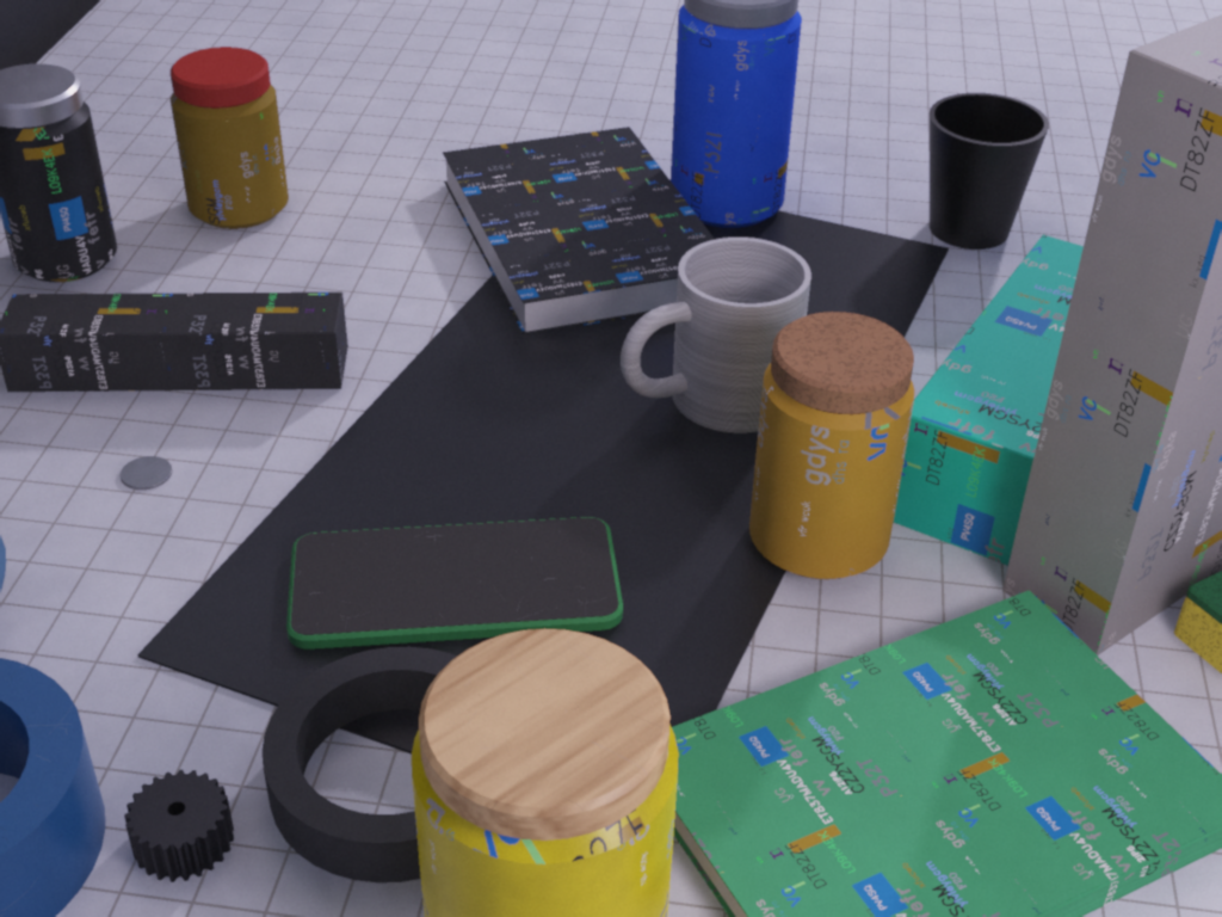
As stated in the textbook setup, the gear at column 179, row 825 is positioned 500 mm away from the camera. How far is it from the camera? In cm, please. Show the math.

Depth = 50.0 cm, as given
Answer: 50.0 cm
